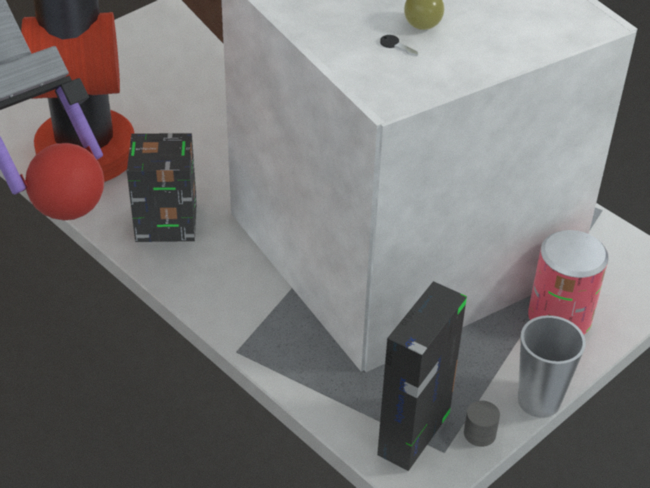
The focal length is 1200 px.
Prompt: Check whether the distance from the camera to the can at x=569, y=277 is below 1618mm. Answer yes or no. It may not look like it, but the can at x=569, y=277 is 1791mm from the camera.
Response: No.

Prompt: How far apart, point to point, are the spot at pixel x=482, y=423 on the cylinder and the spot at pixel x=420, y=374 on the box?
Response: 200mm.

